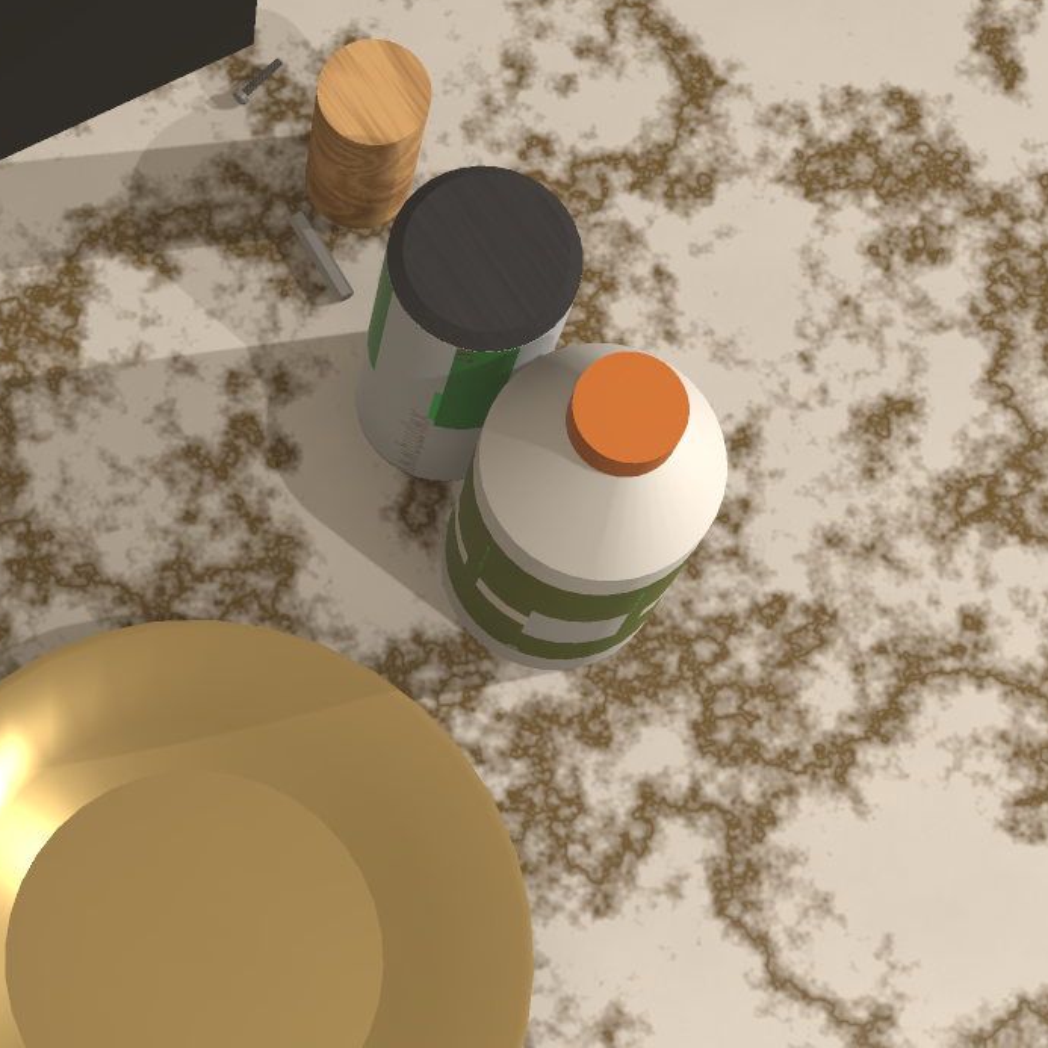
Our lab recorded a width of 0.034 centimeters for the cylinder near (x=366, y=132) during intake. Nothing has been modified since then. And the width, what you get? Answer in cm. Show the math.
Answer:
0.034 centimeters can't be right, so I'll go by the picture.
Depth ≈ 89.4 cm
Edge pixels: (312, 124), (421, 143)
Size in pixels = √((421 − 312)² + (143 − 124)²) = 111 px
Focal length ≈ 3020 px
Actual size = depth × size in pixels ÷ focal length = 89.4 × 111 ÷ 3020 = 3.3 cm
